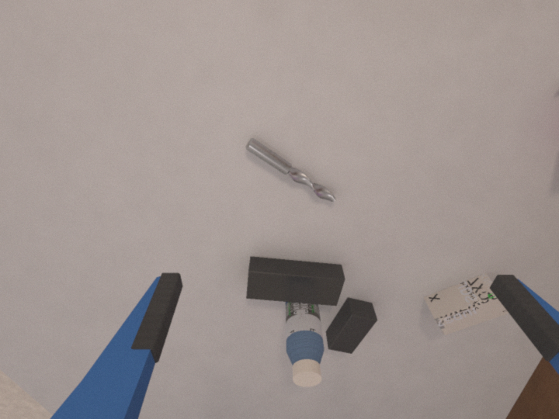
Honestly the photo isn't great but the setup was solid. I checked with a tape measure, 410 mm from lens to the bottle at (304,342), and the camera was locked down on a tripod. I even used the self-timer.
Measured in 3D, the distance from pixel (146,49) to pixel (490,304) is 559 mm.
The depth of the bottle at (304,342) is 410 mm.
